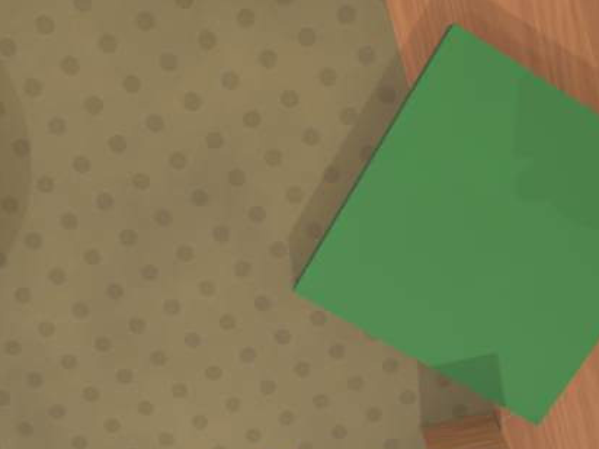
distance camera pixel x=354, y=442 24.2cm
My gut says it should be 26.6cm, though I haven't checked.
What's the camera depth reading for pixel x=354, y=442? 24.2cm
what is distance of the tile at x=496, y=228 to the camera 21.3cm
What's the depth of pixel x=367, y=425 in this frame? 24cm
